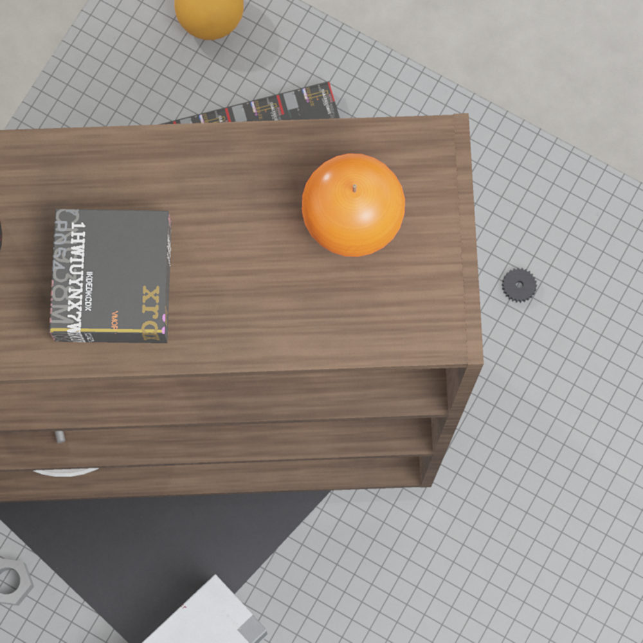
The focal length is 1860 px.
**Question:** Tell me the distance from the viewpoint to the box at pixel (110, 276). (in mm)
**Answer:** 1184 millimetres.

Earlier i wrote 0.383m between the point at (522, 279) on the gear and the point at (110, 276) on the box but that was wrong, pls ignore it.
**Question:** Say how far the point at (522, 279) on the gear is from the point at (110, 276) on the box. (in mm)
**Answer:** 658 millimetres.

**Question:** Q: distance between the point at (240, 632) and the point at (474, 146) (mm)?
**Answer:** 524 millimetres.

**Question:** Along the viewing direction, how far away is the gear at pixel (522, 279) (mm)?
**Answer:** 1757 millimetres.

